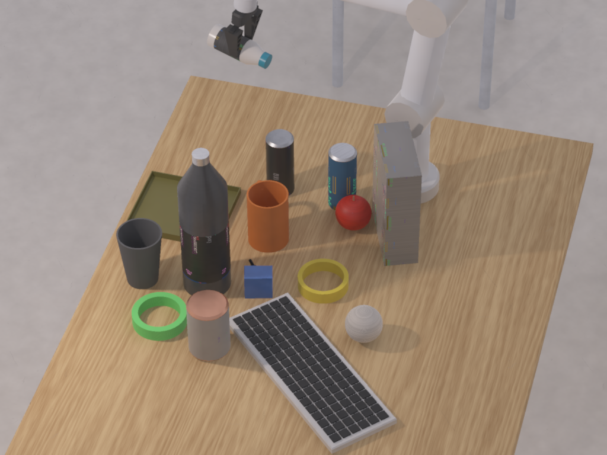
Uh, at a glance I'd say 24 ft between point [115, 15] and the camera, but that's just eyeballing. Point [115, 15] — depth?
18.4 ft
